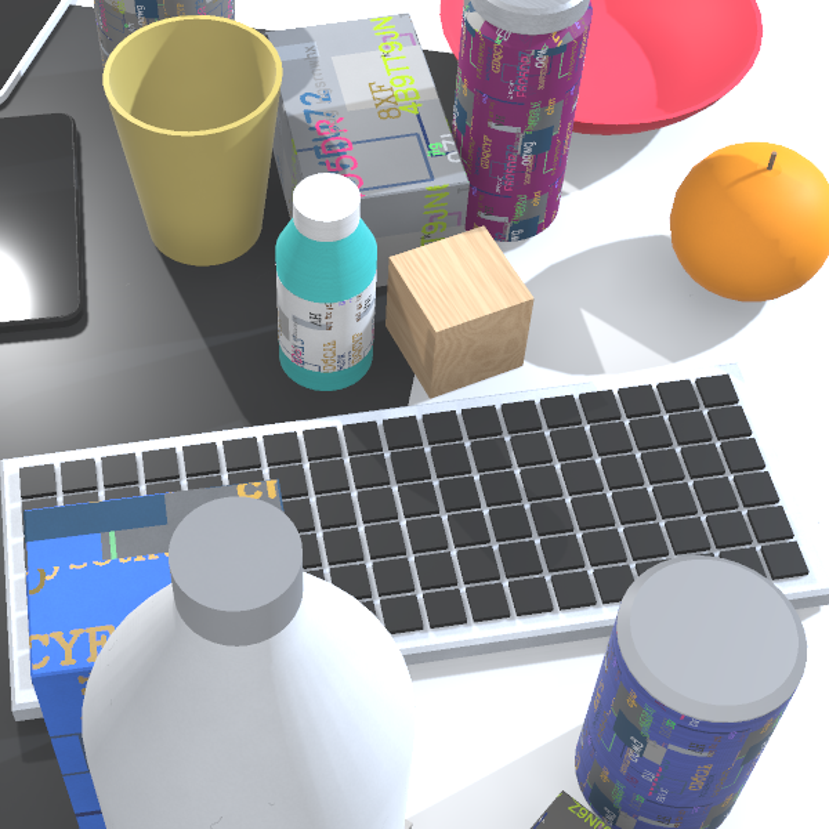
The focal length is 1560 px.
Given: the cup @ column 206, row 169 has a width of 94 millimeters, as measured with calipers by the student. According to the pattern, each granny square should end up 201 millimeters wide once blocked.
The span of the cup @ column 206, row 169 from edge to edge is 94 millimeters.
